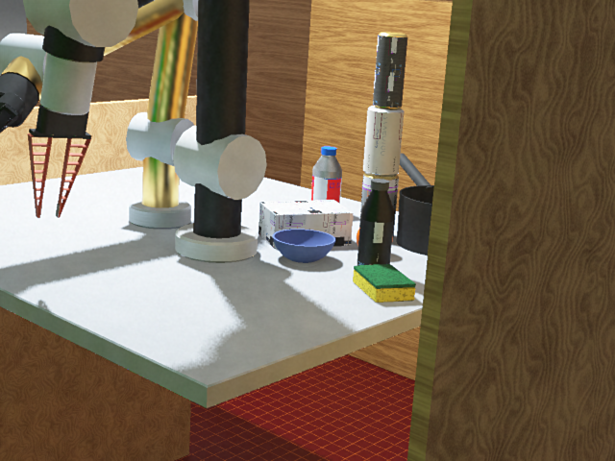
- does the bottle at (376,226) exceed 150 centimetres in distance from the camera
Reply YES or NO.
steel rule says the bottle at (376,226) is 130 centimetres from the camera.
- NO
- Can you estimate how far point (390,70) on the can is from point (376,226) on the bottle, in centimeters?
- about 27.1 centimetres
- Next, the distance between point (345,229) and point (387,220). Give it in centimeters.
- about 16.2 centimetres
